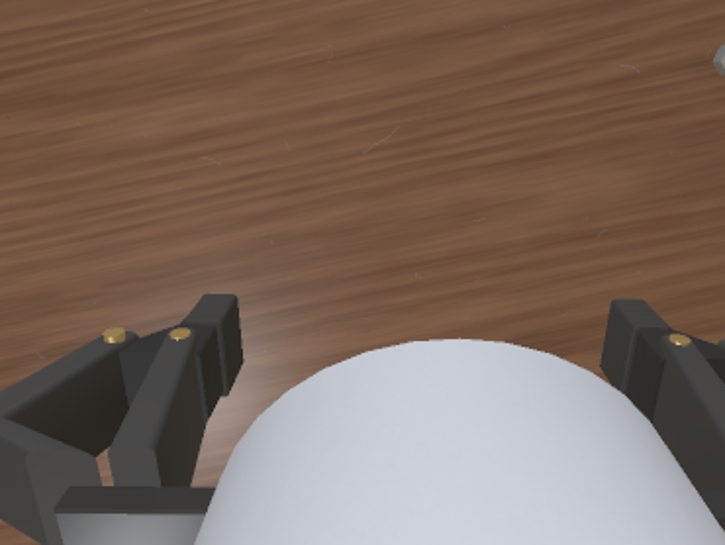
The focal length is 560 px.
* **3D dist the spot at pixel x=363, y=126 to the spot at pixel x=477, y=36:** 63 millimeters
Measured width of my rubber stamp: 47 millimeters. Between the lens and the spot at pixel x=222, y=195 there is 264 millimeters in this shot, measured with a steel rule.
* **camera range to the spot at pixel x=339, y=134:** 254 millimeters
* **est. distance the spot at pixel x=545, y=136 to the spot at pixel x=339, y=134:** 94 millimeters
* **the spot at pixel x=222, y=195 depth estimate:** 264 millimeters
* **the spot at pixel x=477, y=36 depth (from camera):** 238 millimeters
